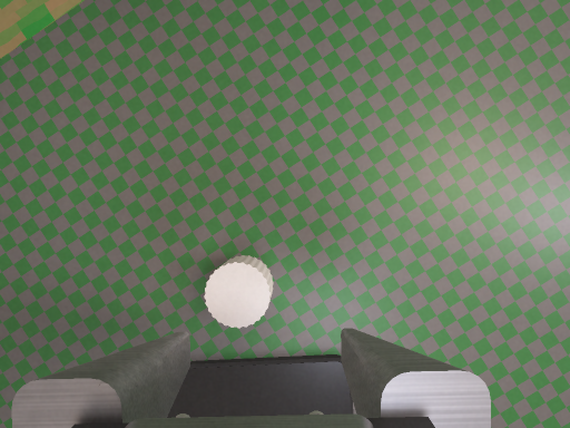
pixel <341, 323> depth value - 24 cm.
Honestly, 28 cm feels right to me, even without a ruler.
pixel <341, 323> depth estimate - 24 cm.
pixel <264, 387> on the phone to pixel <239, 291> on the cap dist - 7 cm.
